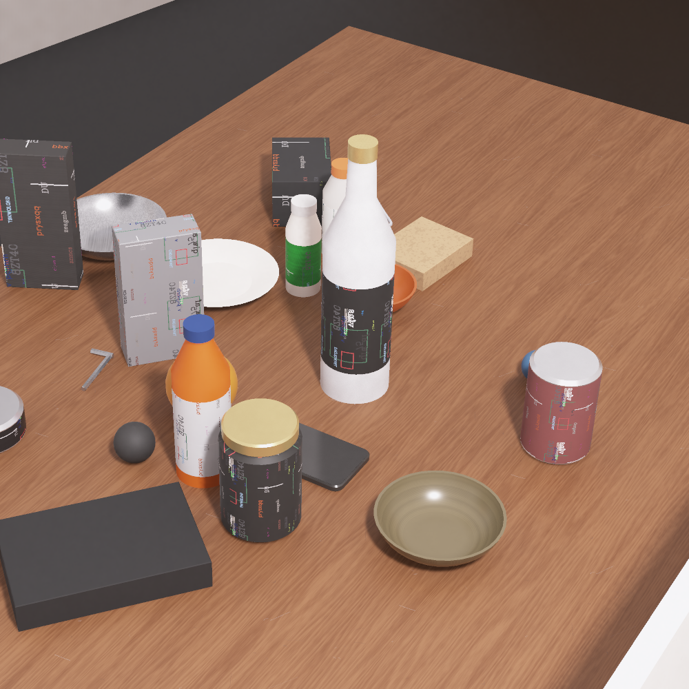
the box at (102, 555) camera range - 1.4m
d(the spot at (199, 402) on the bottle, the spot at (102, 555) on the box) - 0.2m
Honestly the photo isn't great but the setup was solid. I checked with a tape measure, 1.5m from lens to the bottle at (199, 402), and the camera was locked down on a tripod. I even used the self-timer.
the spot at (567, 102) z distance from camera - 2.3m
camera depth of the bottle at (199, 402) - 1.5m
